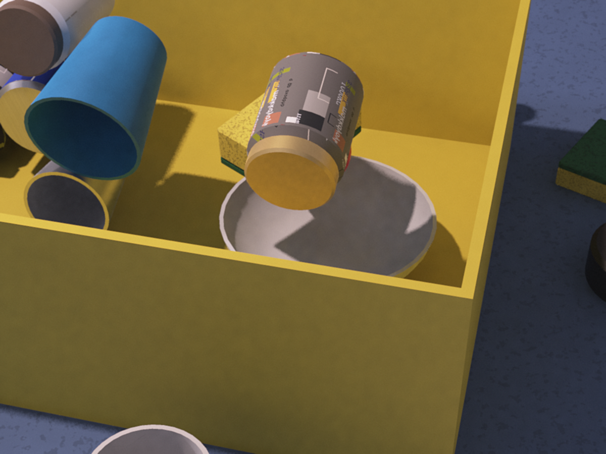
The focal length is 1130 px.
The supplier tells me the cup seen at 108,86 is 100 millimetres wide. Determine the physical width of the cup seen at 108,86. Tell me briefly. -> 100 millimetres
